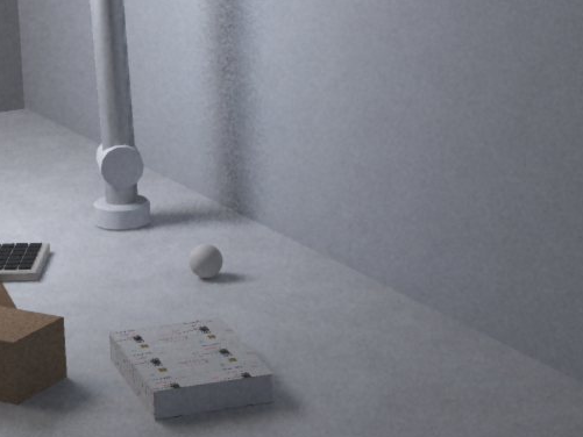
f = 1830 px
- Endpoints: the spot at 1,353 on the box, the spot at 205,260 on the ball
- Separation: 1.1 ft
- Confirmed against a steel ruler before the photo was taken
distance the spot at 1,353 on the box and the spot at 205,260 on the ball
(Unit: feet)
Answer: 1.1 ft.
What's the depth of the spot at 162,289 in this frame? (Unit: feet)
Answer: 5.8 ft.
